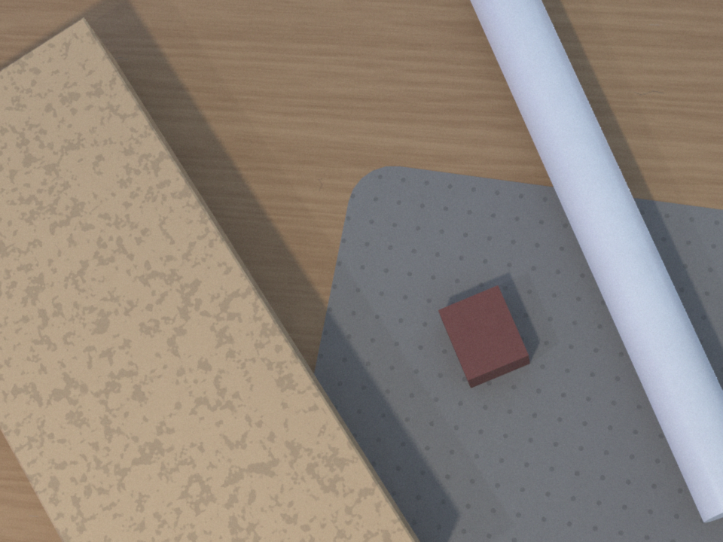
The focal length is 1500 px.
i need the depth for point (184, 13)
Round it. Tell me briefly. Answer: Estimated at 0.61 m.
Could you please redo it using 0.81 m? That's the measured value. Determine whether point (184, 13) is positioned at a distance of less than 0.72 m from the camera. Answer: no
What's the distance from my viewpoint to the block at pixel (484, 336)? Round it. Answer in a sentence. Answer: It's 0.72 m away.
